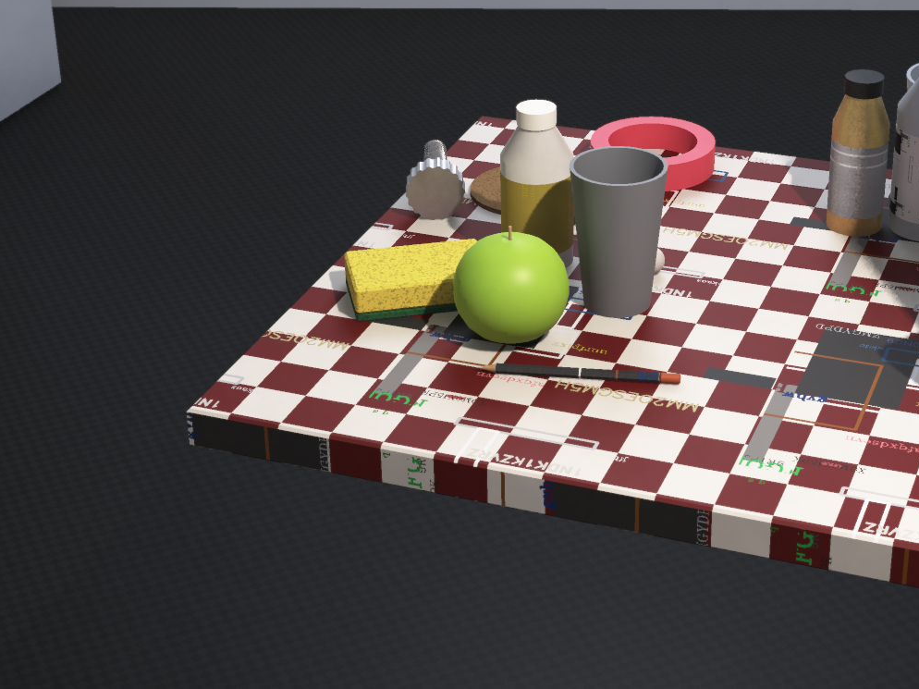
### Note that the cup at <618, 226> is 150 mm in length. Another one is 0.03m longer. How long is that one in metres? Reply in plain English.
That would be 0.18m.

